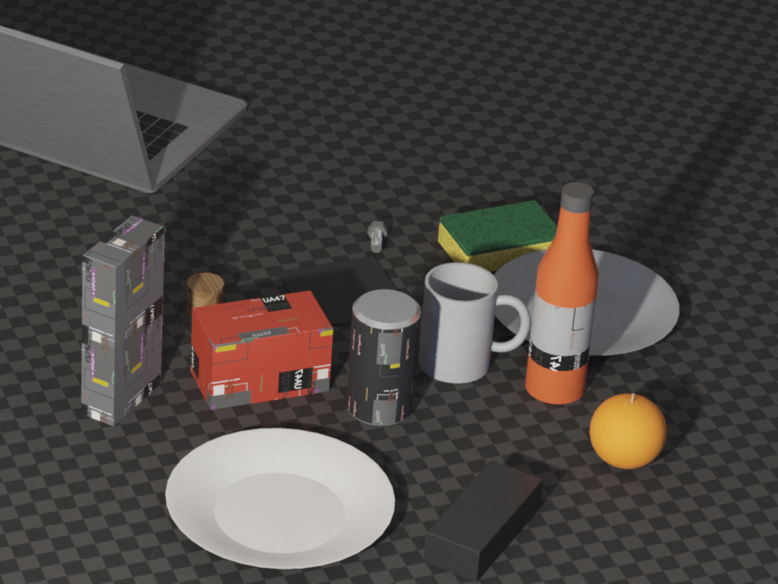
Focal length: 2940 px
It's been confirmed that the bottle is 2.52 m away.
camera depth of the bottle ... 2.52 m
